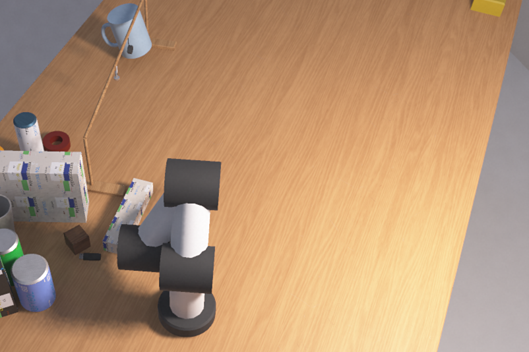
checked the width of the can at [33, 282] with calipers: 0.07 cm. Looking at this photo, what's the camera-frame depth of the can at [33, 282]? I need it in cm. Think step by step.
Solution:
0.07 cm can't be right, so I'll go by the picture.
True size ≈ 7.1 cm
Edge pixels: (15, 287), (50, 278)
Size in the image = √((50 − 15)² + (287 − 278)²) = 36 px
Focal length ≈ 700 px
Distance = focal length × true size ÷ size in the image = 700 × 7.1 ÷ 36 = 138.1 cm
